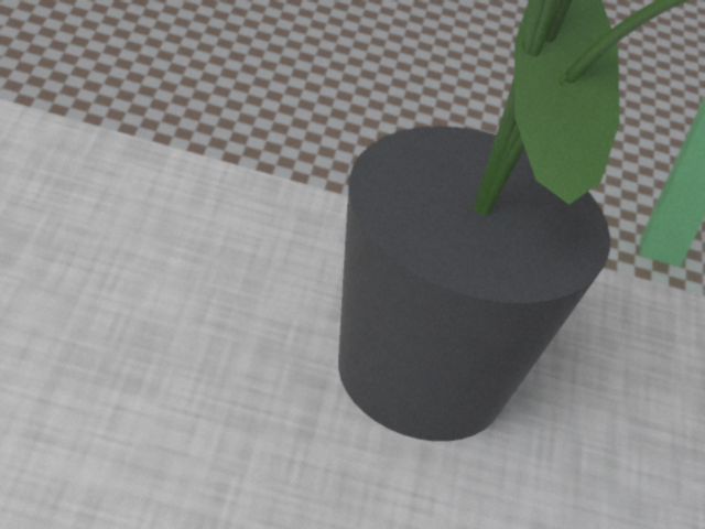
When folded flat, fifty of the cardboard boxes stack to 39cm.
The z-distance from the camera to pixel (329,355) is 50.4cm.
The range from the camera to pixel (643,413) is 51.6cm.
